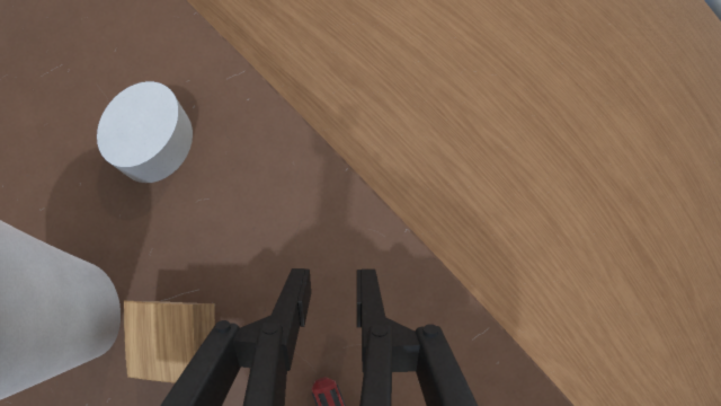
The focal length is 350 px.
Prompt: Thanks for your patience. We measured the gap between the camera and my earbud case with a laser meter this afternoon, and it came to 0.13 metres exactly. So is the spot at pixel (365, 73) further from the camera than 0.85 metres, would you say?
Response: yes

